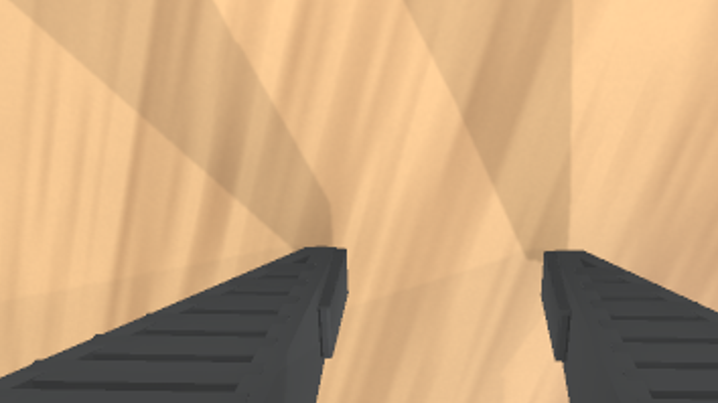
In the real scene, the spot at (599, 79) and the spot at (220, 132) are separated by 59 mm, point to point.
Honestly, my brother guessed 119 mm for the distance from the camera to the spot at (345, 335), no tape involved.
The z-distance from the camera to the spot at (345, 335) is 124 mm.
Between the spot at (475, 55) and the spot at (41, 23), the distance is 65 mm.
